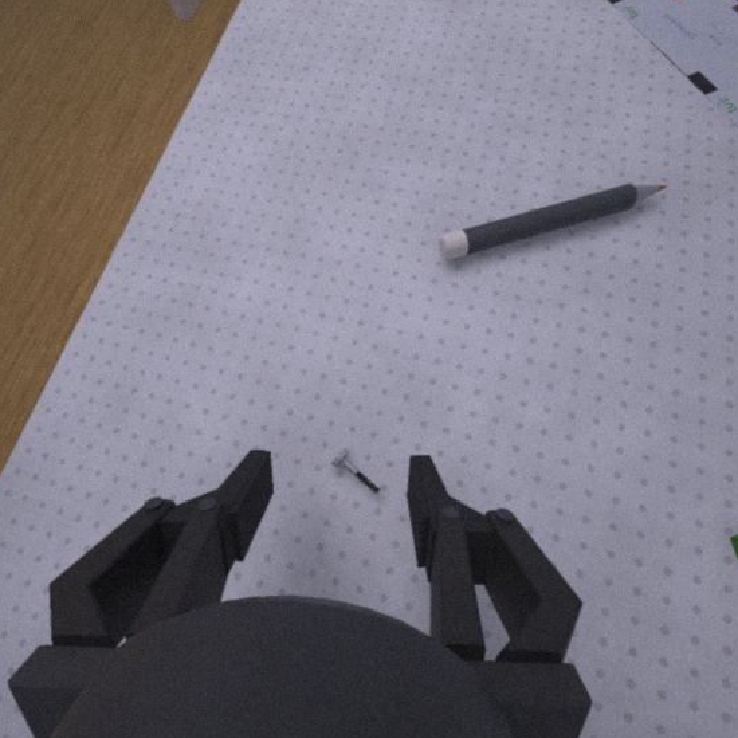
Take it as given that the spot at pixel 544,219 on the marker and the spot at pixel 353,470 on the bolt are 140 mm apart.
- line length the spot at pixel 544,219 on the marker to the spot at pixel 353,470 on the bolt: 140 mm.
